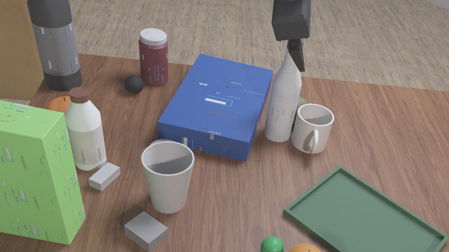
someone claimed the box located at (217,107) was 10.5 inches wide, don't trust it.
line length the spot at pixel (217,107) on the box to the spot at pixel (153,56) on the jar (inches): 7.8
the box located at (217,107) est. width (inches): 7.6
